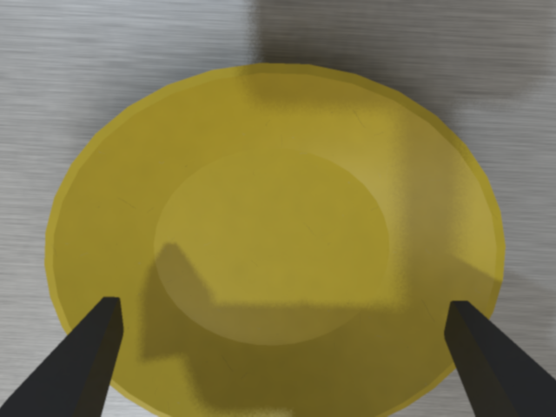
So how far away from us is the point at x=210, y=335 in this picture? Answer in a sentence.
The camera is separated from the point at x=210, y=335 by 9.6 inches.

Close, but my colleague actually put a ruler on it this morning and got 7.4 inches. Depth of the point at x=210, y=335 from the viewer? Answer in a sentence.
The distance between the lens and the point at x=210, y=335 is 7.4 inches.

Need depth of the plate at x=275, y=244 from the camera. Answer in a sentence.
The plate at x=275, y=244 sits 6.8 inches from the camera.

